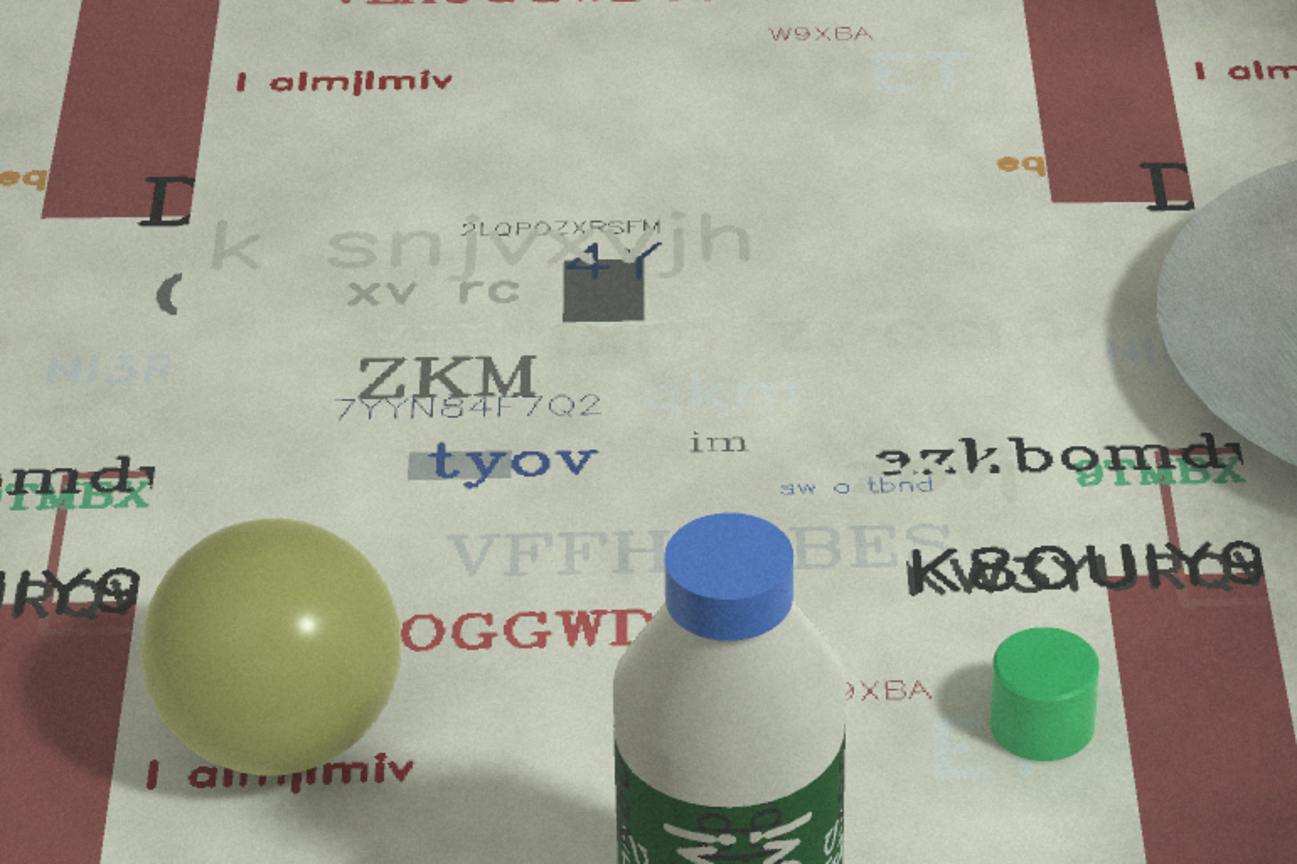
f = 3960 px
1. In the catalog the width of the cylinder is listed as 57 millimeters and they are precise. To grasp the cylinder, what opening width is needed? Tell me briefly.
57 millimeters wide.
